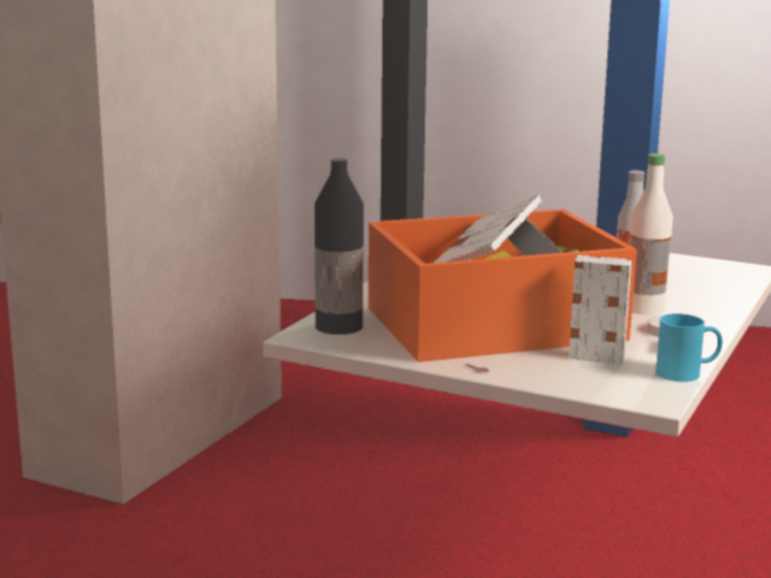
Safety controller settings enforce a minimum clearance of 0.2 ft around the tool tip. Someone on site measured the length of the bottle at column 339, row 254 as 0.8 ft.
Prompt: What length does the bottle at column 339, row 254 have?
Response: 0.8 ft

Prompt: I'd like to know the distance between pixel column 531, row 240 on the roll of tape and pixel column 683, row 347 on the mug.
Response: Approx. 0.9 ft

